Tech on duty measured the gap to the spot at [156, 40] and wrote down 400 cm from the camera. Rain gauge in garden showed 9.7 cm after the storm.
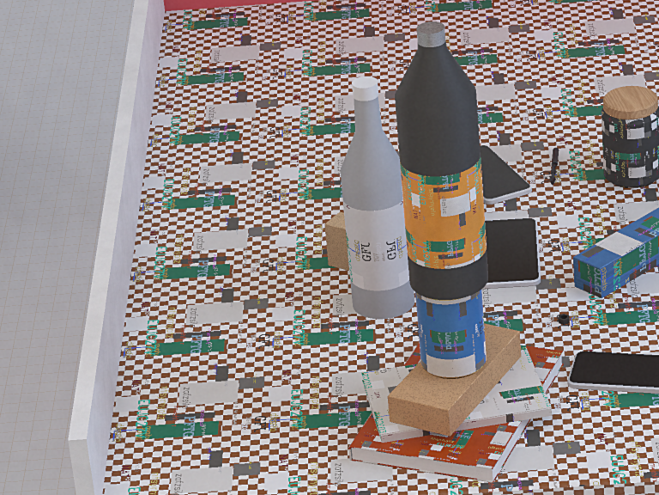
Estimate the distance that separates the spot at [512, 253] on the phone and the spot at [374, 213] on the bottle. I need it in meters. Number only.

0.23

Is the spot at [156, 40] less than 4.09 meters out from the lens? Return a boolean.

True

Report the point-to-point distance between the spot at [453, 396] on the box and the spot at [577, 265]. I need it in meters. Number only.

0.34

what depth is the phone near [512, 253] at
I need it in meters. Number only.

3.46

